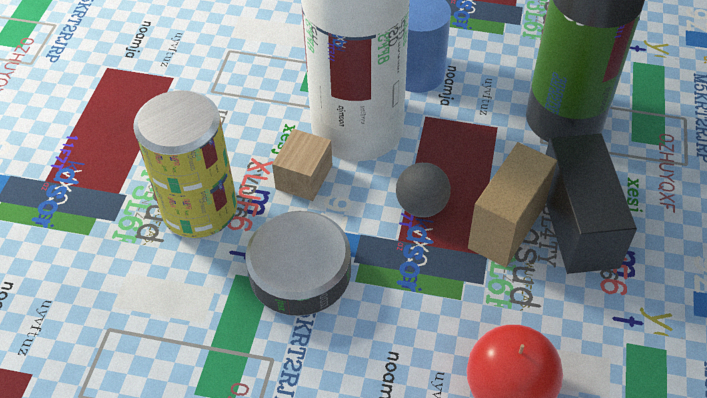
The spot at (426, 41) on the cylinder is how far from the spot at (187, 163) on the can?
262 mm
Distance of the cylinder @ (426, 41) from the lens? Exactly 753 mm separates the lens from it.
753 mm
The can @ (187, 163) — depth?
631 mm
